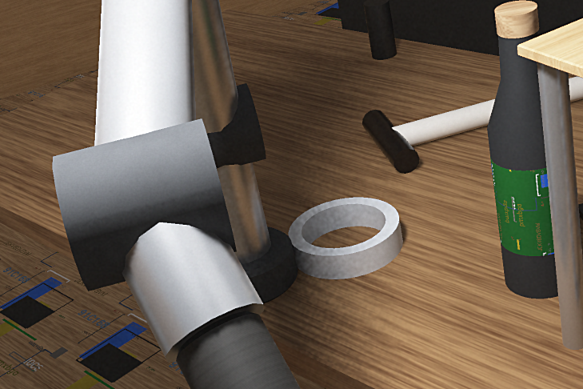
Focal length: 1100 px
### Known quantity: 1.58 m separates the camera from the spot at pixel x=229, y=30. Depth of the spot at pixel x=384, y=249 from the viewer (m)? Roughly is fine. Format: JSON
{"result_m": 0.94}

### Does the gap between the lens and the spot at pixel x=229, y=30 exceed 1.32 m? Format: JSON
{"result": true}

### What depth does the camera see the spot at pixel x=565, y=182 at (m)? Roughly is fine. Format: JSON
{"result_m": 0.74}

